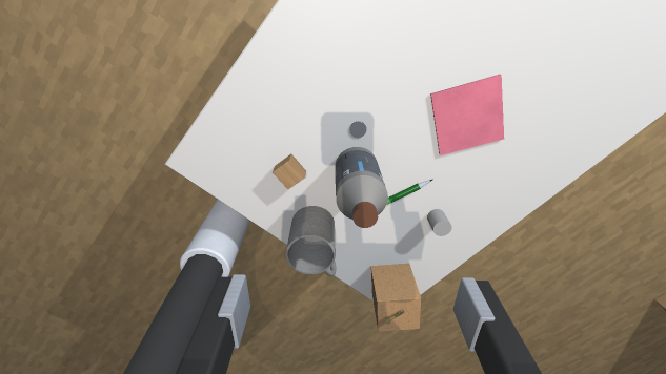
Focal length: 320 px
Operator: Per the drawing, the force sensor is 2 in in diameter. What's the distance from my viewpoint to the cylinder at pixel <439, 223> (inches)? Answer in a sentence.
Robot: The distance between the lens and the cylinder at pixel <439, 223> is 21 in.
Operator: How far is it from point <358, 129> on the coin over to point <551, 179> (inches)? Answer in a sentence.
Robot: From point <358, 129> on the coin to point <551, 179> it is 13 in.
